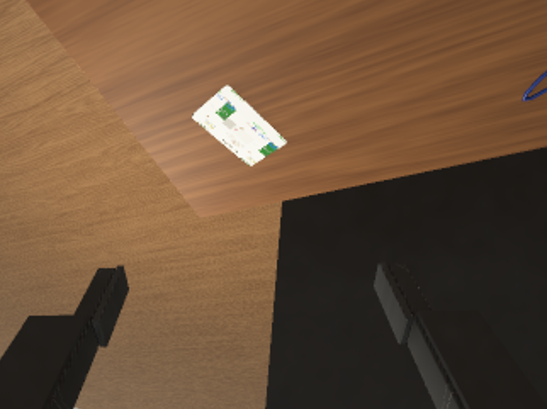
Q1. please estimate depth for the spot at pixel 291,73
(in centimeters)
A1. 35.6 centimeters.

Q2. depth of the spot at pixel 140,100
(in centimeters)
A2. 38.4 centimeters.

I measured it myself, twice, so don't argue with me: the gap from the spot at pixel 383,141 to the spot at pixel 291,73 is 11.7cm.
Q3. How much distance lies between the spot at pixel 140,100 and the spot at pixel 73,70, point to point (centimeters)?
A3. 87.3 centimeters.

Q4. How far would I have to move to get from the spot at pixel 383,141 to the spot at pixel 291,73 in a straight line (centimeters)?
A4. 11.7 centimeters.

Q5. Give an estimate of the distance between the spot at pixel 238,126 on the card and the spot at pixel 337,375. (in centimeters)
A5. 43.4 centimeters.

